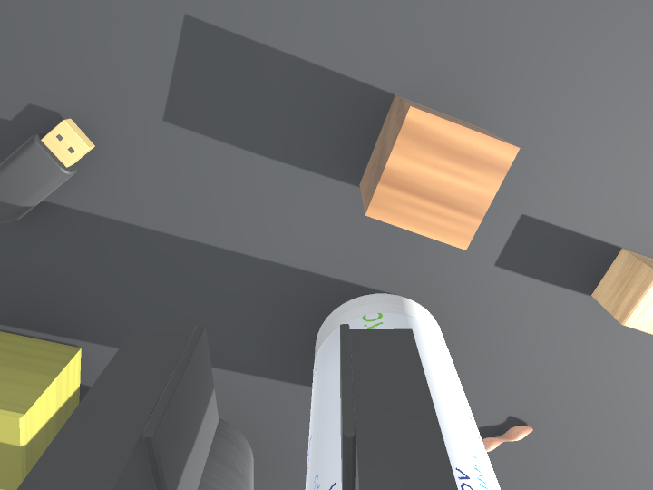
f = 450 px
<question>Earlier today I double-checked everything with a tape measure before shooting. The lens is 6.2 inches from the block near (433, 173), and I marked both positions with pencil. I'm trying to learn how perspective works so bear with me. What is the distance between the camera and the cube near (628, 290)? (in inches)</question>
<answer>7.8 inches.</answer>
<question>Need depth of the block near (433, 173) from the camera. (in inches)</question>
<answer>6.2 inches.</answer>
